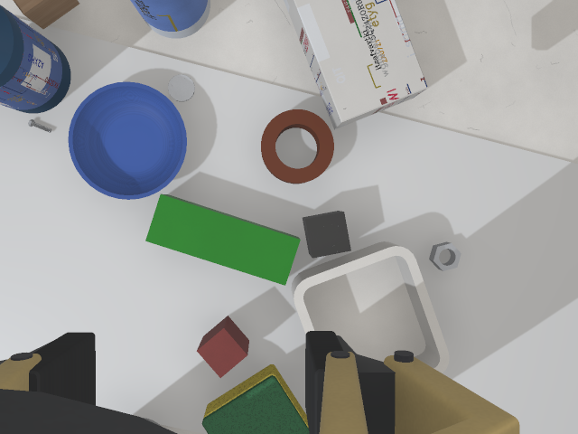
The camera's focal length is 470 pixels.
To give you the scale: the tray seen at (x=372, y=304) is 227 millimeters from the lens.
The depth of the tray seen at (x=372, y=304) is 227 millimeters.
